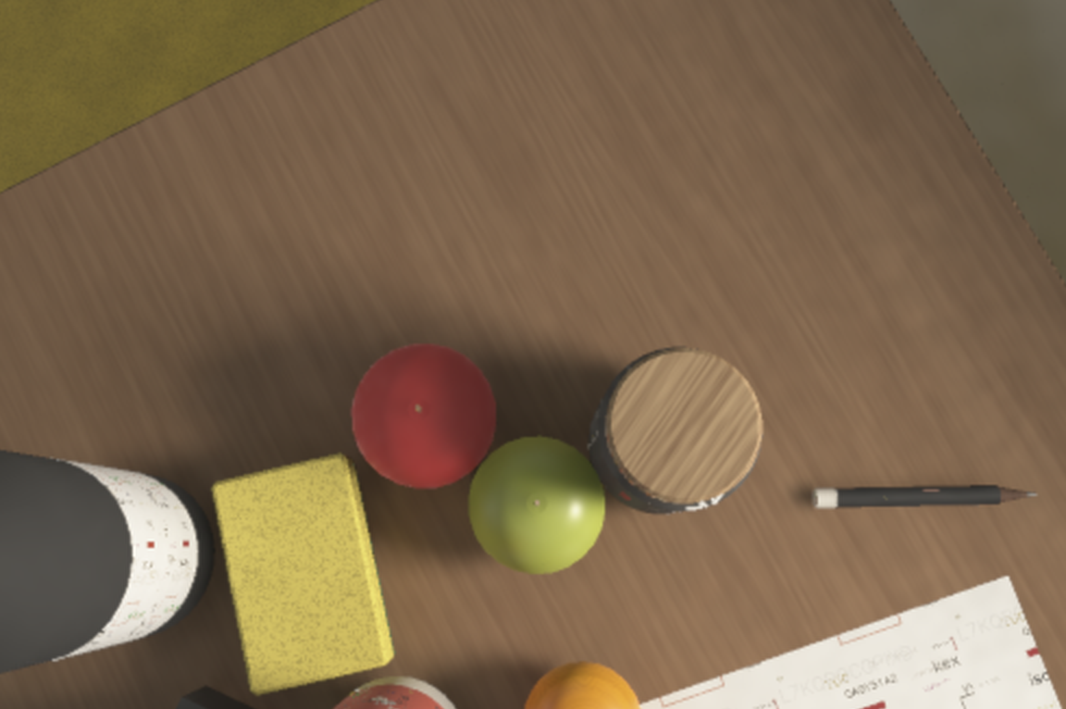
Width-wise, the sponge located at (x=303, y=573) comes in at 7.4 cm.
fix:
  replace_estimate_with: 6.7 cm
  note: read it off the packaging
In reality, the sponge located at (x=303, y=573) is 6.7 cm wide.
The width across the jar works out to 7.1 cm.
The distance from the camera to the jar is 55.7 cm.
